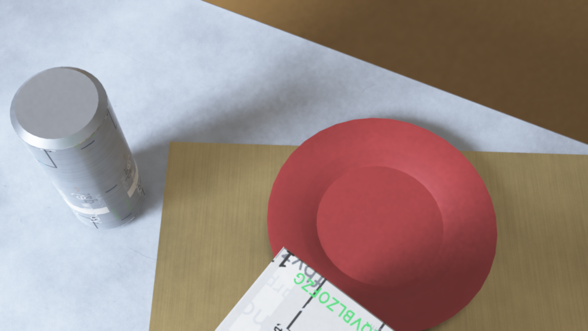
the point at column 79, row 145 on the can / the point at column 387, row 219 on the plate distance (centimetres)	22.5
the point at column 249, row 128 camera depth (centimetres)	51.6
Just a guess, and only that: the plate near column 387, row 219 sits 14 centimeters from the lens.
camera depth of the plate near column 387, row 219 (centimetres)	48.3
